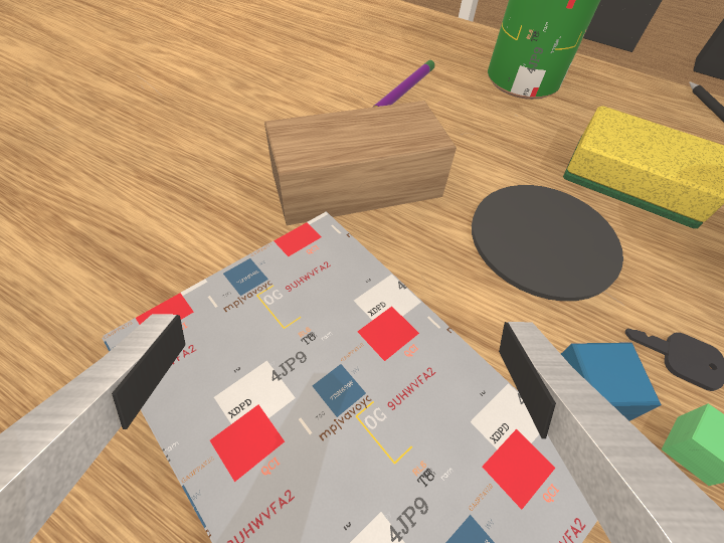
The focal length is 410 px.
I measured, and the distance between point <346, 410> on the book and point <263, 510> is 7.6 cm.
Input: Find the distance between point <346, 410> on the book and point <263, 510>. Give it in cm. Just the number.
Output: 7.6
